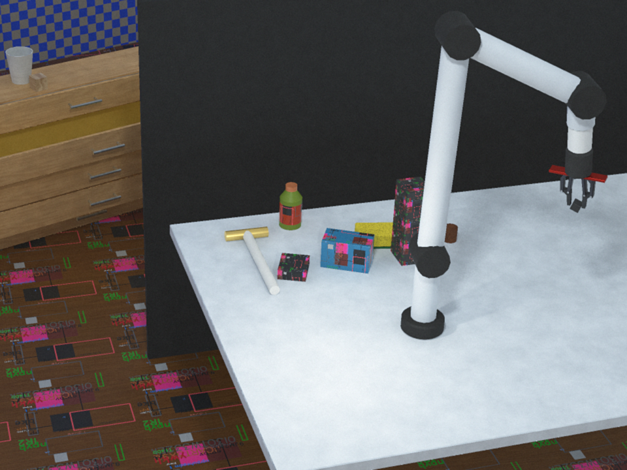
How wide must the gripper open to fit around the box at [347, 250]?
0.13m
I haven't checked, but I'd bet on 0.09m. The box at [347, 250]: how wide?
0.13m
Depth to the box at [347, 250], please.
3.14m
